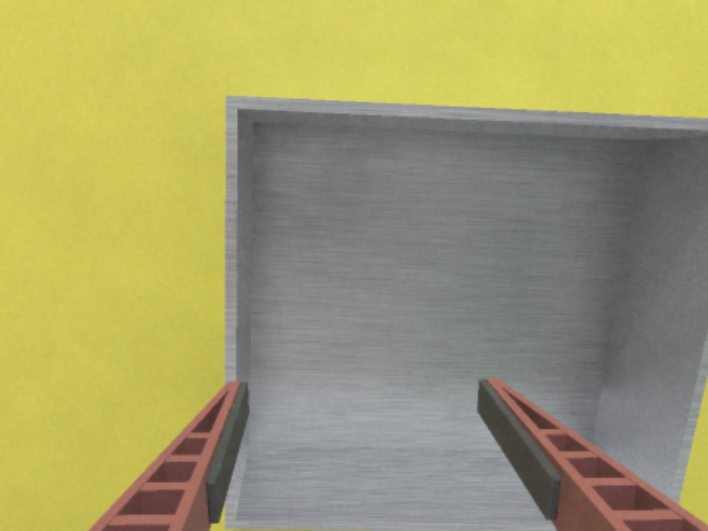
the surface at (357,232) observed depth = 20.4cm
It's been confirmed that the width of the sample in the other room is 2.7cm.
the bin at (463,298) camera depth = 21.6cm
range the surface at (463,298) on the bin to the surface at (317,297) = 6.5cm
